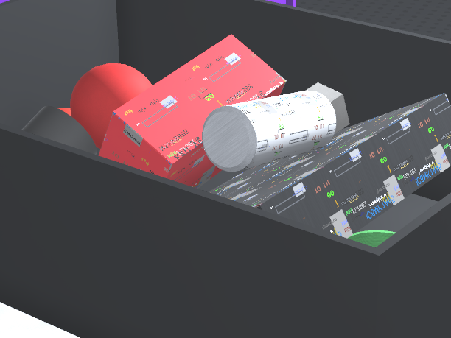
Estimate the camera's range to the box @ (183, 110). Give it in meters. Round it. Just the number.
1.04
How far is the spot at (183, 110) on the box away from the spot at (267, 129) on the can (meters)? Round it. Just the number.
0.1
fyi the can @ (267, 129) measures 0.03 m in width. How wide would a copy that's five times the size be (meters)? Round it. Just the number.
0.15
